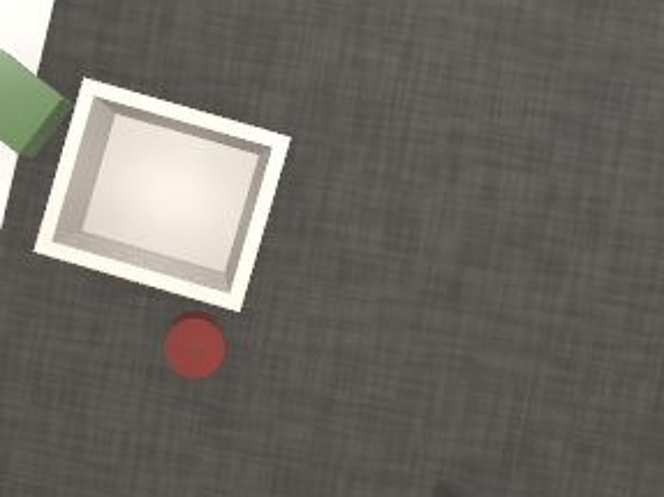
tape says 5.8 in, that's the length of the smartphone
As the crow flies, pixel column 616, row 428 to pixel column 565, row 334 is 2.3 in.
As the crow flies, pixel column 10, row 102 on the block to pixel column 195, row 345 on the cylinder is 6.2 in.
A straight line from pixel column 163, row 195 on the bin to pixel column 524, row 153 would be 7.9 in long.
